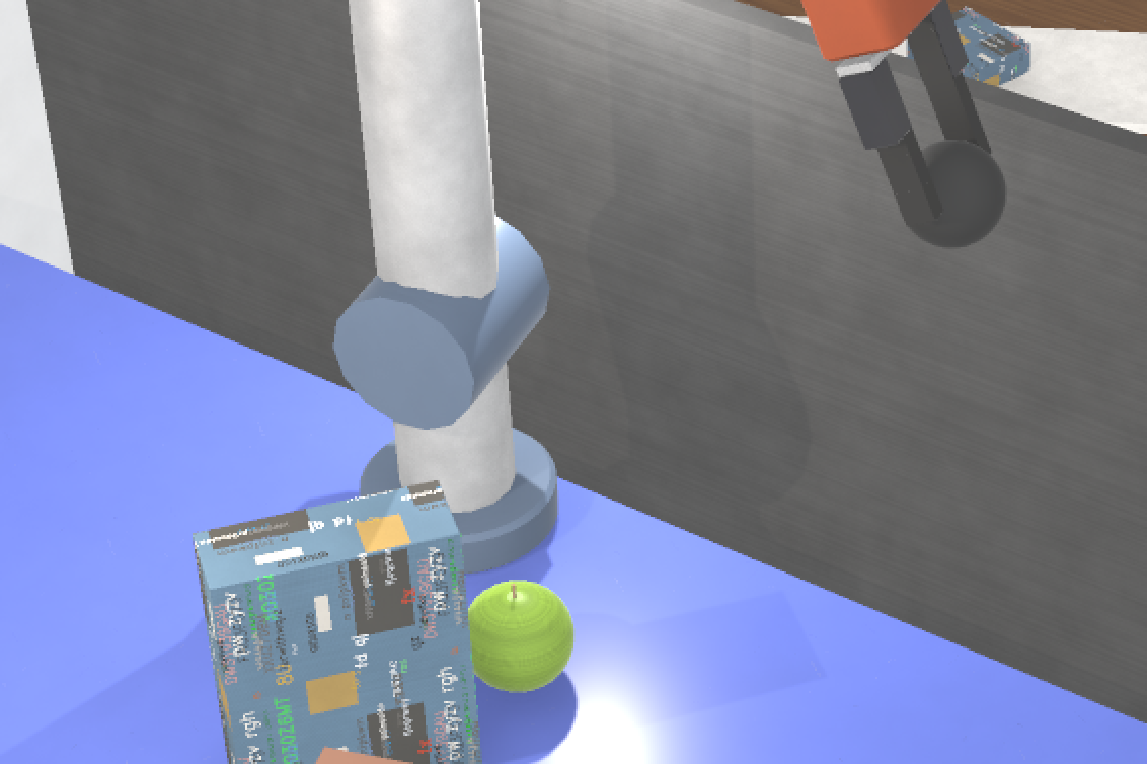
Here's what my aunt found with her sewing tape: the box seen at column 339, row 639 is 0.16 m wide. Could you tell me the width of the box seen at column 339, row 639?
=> 0.16 m.
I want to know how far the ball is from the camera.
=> 2.05 m.
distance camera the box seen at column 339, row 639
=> 2.13 m.
